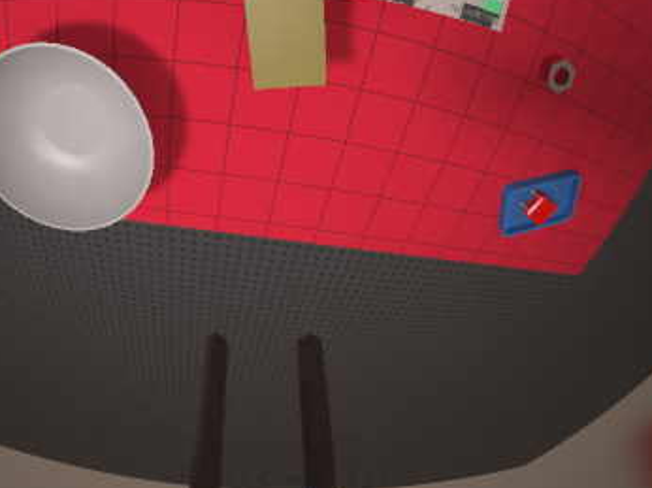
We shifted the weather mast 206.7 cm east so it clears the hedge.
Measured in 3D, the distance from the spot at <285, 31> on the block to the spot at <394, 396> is 238.2 cm.
